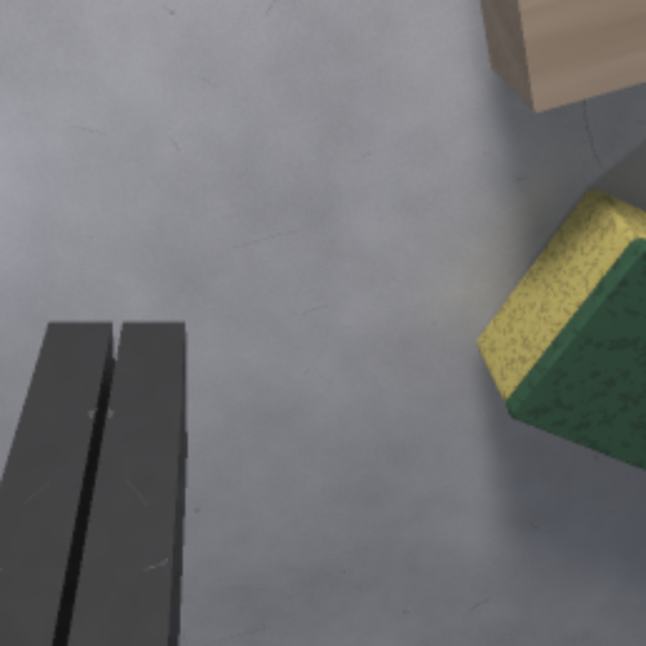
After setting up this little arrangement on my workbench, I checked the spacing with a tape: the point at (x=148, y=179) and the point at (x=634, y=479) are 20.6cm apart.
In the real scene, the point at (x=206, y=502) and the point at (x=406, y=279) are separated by 11cm, point to point.
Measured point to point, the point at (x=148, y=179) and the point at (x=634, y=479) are 20.6cm apart.
